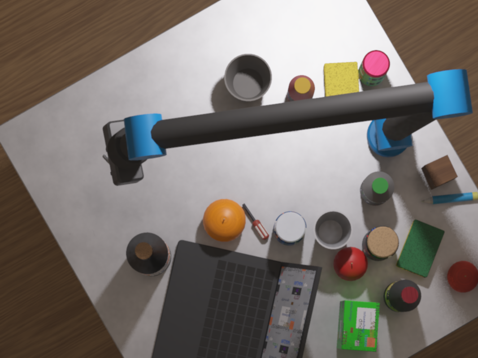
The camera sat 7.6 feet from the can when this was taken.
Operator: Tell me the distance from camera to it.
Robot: Depth: 7.6 feet.
